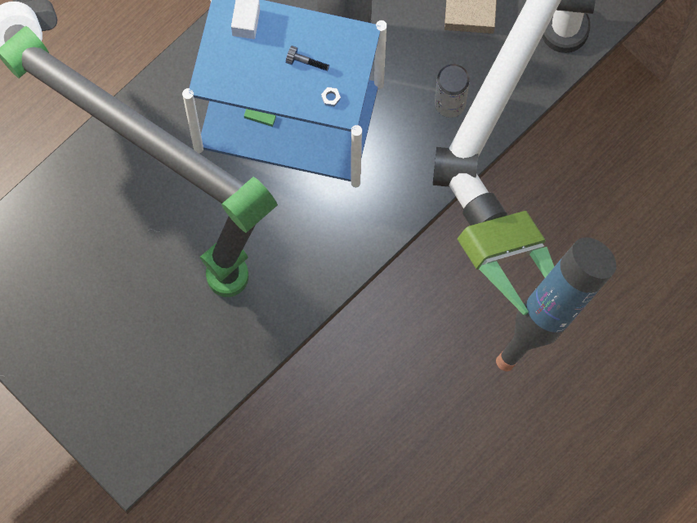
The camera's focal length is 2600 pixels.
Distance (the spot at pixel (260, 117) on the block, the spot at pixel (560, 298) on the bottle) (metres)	0.65
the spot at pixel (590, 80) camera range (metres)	5.04
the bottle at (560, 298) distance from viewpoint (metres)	3.99
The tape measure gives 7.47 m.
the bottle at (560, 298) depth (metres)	7.47
